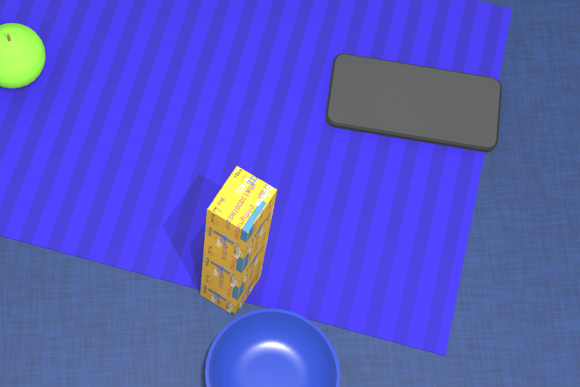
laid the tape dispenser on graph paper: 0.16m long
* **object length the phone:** 0.16m
